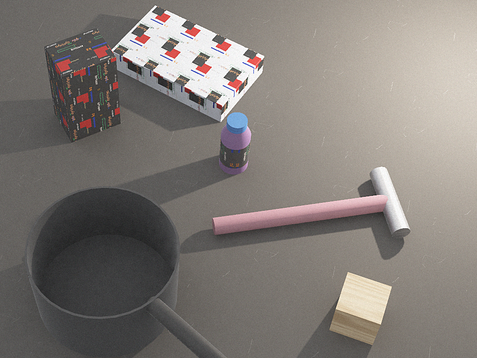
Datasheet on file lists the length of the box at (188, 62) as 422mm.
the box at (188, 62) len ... 422mm
